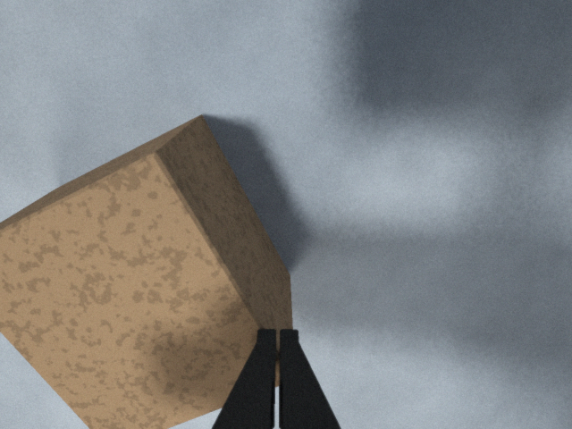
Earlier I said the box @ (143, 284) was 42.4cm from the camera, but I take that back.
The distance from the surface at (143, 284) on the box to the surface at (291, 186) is 6.9cm.
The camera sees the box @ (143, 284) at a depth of 9.7cm.
